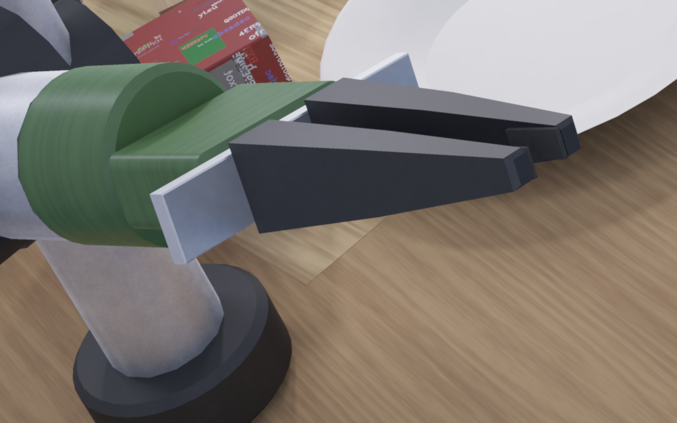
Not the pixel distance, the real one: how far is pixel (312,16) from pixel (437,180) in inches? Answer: 26.8 inches
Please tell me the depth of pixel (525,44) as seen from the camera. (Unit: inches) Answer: 50.3 inches
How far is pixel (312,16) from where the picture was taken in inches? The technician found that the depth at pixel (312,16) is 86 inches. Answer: 86 inches
